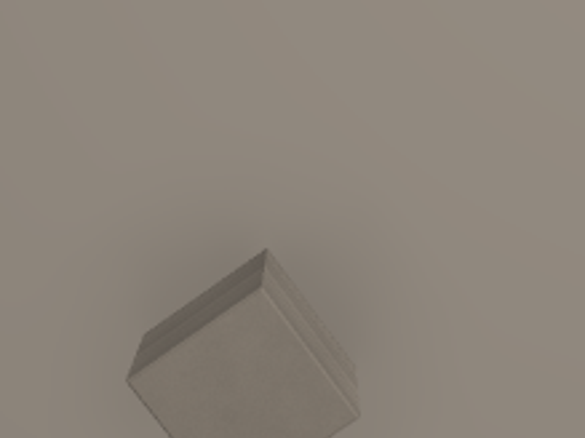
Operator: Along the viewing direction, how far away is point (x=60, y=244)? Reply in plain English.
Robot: I'd estimate 417 mm.
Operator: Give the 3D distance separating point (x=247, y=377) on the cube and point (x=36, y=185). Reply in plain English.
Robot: About 85 mm, straight-line.
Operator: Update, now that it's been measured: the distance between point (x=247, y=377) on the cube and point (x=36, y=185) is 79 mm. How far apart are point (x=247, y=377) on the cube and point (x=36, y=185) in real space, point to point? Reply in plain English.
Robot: No need to estimate: it's 79 mm.
